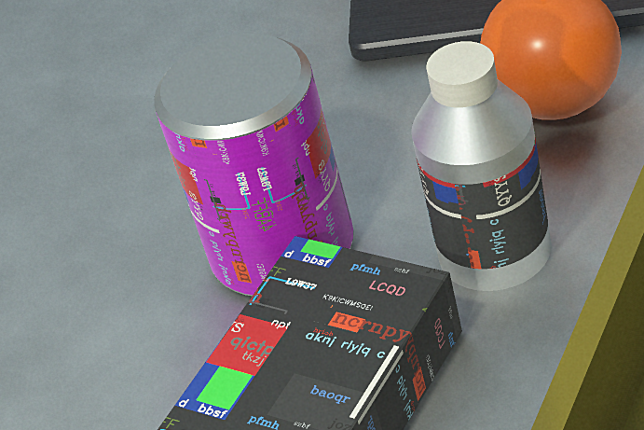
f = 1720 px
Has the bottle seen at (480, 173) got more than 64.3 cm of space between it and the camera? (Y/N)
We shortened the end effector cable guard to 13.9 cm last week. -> Y
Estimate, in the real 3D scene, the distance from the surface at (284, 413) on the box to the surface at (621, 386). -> 14.3 cm
